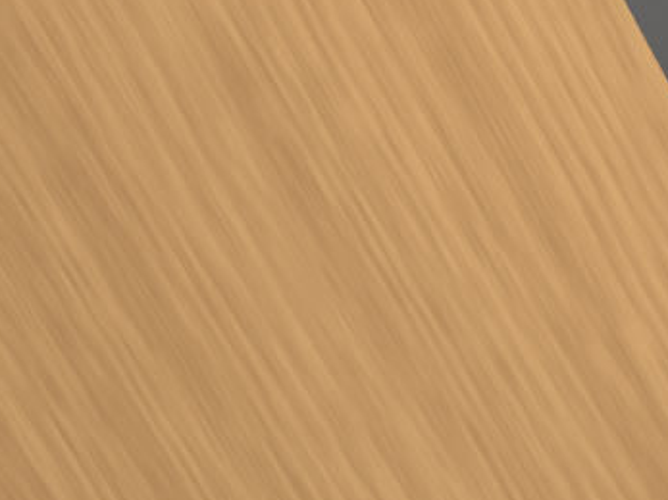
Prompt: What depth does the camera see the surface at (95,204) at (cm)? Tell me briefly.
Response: In camera coordinates, the surface at (95,204) has a depth of 23 cm.

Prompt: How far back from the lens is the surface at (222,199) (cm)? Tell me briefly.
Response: Along the camera's viewing axis, the surface at (222,199) is 23 cm out.

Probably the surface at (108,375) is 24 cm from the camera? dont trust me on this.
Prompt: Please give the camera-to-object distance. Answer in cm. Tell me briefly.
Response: Relative to the camera, the surface at (108,375) sits at a depth of 23 cm.

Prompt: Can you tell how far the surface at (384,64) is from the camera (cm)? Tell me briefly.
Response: The distance from the camera to the surface at (384,64) is 22 cm.

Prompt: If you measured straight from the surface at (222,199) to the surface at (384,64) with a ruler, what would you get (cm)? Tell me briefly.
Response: The distance from the surface at (222,199) to the surface at (384,64) is 5 cm.

